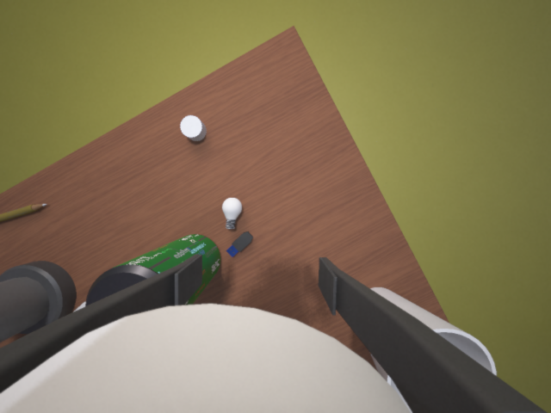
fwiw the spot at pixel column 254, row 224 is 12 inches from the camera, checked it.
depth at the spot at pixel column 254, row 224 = 12 inches
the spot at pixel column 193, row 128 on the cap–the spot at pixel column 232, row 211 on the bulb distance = 5.2 inches
